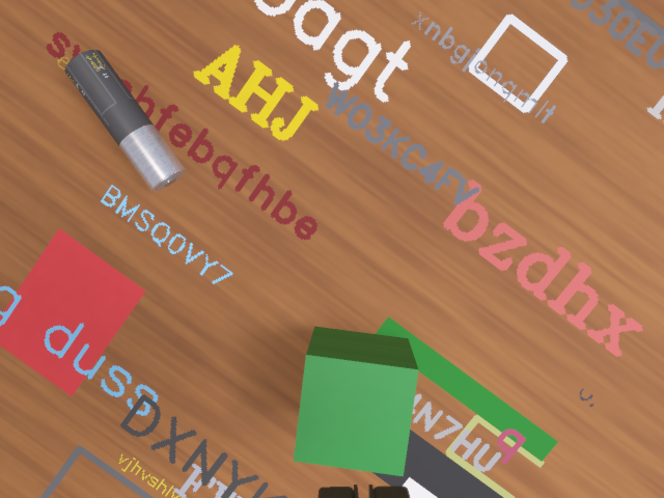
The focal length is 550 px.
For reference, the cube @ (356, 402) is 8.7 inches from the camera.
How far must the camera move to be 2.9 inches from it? 5.8 inches
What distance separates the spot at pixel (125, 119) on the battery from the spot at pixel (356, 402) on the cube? roughly 6.2 inches
